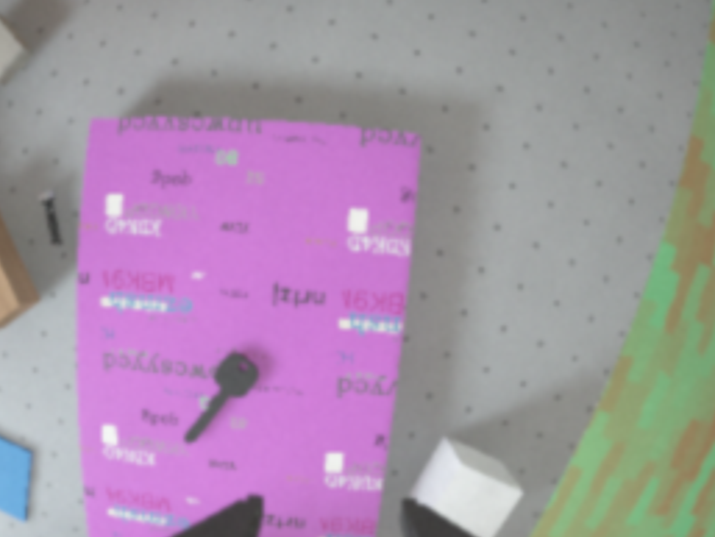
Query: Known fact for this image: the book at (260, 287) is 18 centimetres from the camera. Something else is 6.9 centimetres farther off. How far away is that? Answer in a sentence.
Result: Going by the figure you gave, it's 24.9 centimetres.
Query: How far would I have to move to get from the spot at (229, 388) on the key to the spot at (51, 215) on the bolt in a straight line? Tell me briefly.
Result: Straight line: 10.2 centimetres.
